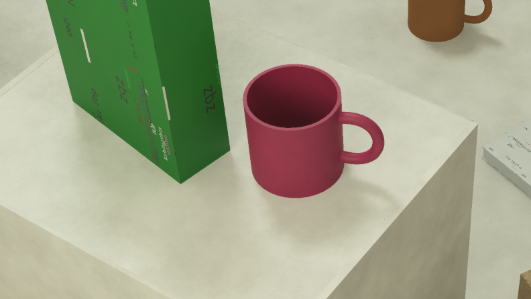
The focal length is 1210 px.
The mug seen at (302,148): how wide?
91 millimeters
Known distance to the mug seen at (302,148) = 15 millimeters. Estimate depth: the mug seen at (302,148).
It looks closer to 963 millimeters, so I'd double-check that 15 millimeters.
